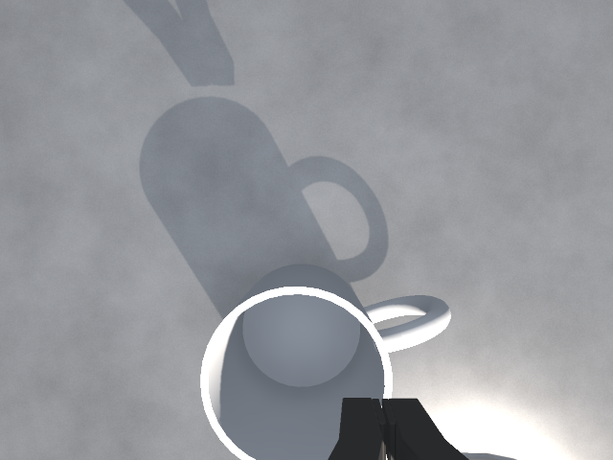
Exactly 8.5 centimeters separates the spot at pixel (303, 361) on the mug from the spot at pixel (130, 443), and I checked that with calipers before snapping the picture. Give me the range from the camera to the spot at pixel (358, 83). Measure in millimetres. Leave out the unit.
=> 209
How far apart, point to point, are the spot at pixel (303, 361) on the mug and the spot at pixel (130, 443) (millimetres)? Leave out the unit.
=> 85
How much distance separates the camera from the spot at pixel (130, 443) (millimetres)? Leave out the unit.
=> 214
